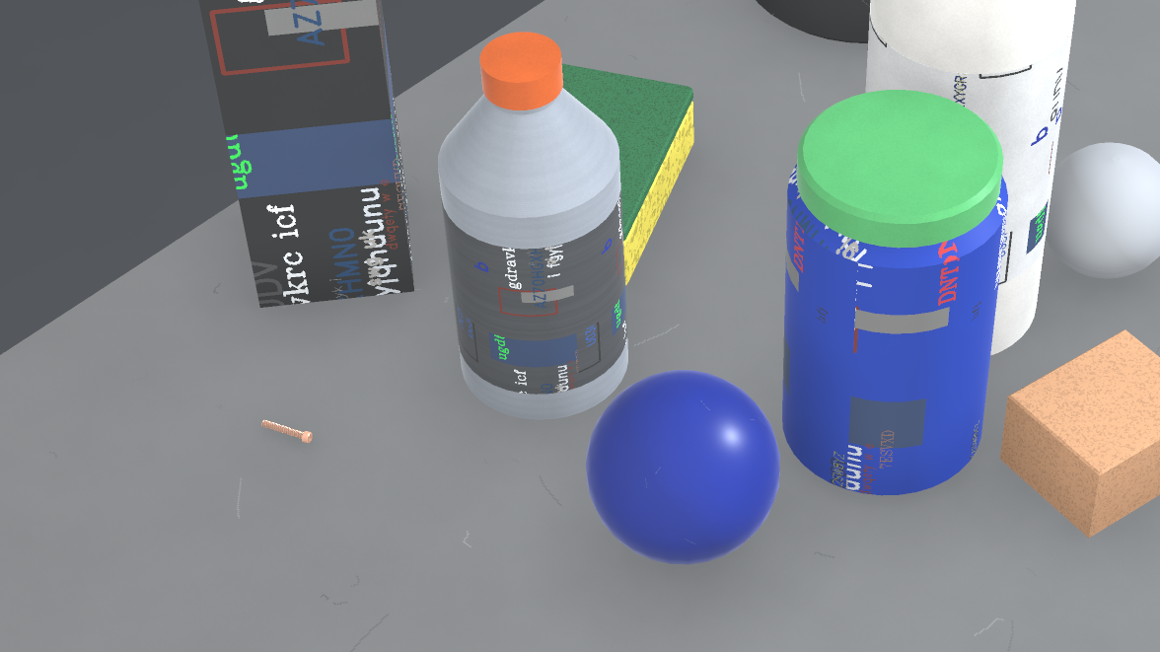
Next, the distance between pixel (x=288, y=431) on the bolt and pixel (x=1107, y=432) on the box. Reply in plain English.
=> It comes to 32.3 cm.
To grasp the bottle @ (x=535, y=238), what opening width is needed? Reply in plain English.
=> Probably around 6.8 cm.
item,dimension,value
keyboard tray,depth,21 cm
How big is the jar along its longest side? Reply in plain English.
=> Around 15.8 cm, longest side.
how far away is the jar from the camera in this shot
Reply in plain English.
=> Close to 83.1 cm.
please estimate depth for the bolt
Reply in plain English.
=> I'd estimate 94.9 cm.
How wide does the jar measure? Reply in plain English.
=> 7.7 cm wide.
